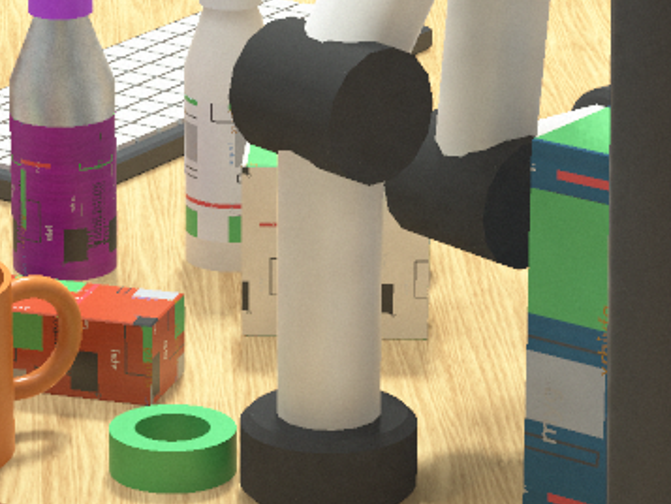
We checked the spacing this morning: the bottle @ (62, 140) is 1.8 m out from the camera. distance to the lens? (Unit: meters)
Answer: 1.8 m
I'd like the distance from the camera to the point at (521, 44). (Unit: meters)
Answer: approximately 1.6 m
